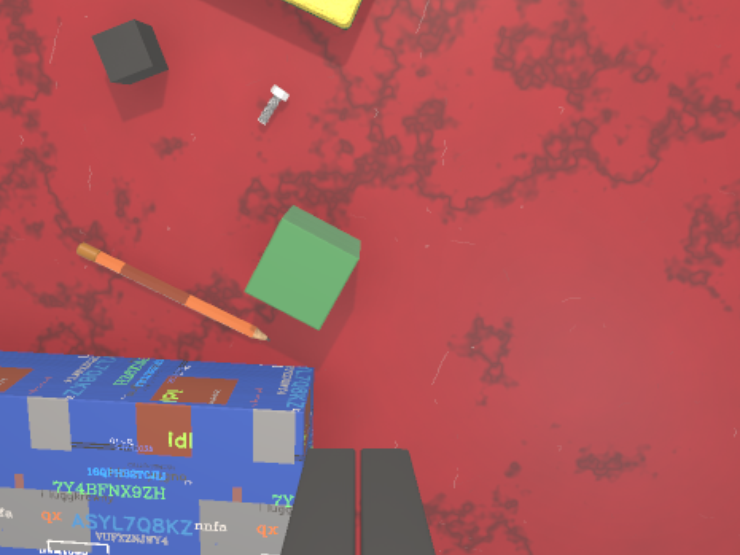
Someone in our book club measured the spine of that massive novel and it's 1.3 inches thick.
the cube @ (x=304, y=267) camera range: 12.4 inches
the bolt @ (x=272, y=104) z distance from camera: 13 inches
